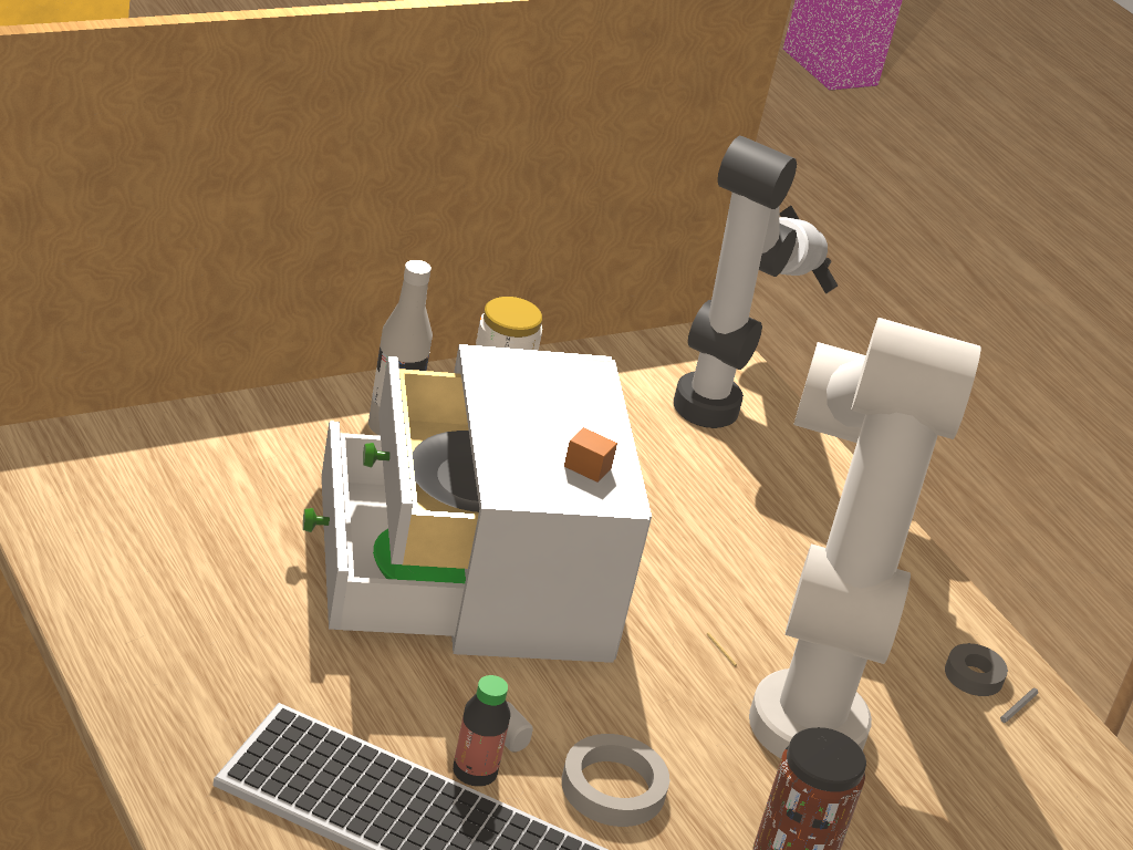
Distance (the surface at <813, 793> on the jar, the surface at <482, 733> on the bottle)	0.33 meters
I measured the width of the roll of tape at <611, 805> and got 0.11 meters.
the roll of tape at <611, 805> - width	0.11 meters
